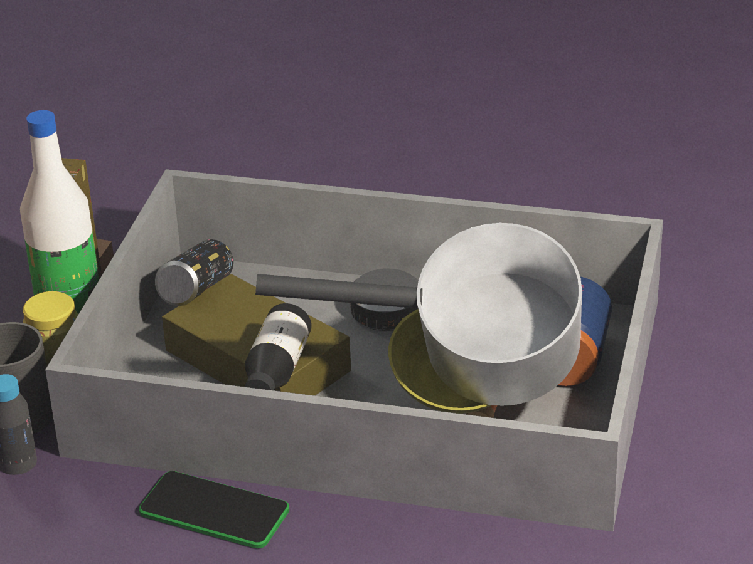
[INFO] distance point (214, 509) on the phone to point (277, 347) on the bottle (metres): 0.19
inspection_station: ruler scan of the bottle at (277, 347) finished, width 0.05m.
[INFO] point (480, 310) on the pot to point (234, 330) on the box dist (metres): 0.29
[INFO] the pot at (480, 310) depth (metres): 2.08
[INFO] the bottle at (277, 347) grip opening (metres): 0.05
